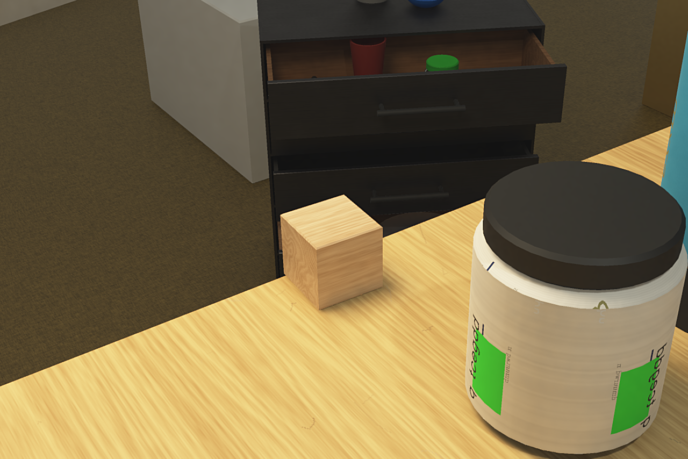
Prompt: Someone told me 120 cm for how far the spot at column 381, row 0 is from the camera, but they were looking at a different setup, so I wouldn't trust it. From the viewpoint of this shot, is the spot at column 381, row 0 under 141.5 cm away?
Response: nope

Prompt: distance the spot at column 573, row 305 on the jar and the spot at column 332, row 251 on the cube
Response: roughly 15.8 cm

